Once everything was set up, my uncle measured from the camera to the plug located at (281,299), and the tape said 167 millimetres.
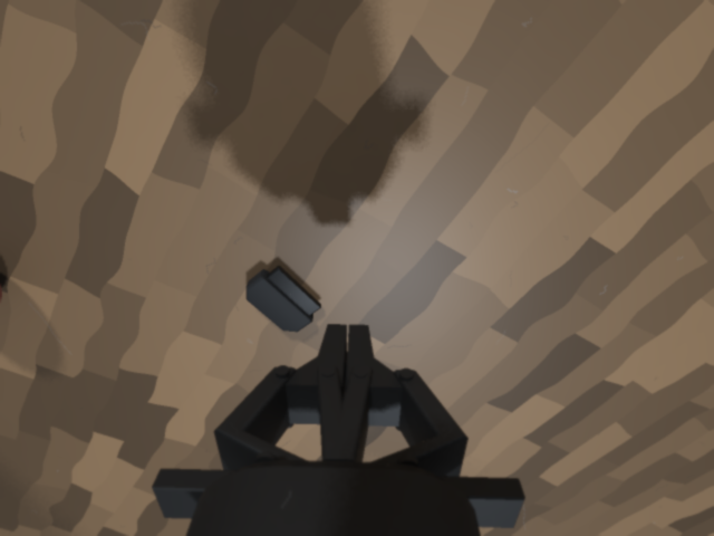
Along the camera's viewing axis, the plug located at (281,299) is 167 millimetres out.
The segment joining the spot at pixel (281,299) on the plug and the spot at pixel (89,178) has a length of 84 millimetres.
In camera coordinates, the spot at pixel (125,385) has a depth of 202 millimetres.
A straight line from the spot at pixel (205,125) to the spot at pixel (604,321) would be 187 millimetres long.
